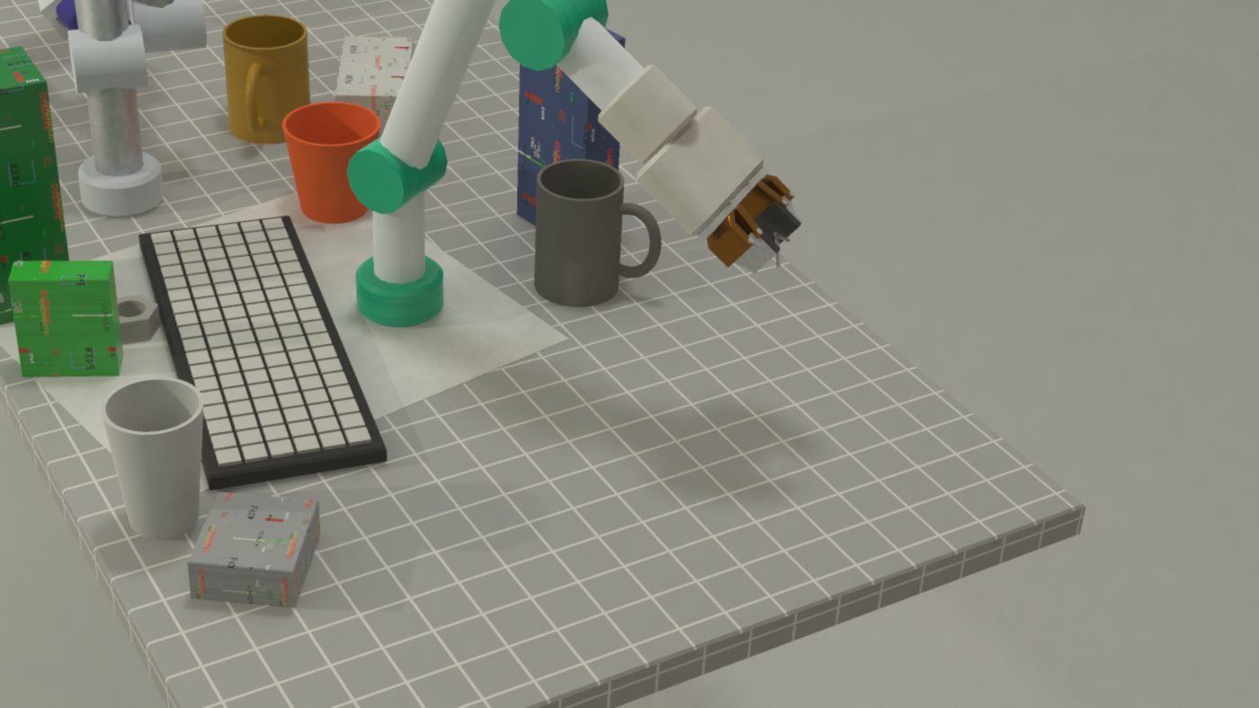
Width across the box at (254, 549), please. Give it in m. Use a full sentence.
The width across the box at (254, 549) works out to 0.08 meters.
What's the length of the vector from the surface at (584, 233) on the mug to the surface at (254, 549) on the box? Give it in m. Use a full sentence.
The segment joining the surface at (584, 233) on the mug and the surface at (254, 549) on the box has a length of 0.43 meters.
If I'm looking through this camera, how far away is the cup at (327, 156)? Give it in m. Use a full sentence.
The distance from the camera to the cup at (327, 156) is 1.69 meters.
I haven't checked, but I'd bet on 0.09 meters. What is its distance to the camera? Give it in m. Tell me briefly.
The scene depth at the cup at (327, 156) is 1.69 meters.
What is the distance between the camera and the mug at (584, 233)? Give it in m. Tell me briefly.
The scene depth at the mug at (584, 233) is 1.61 meters.
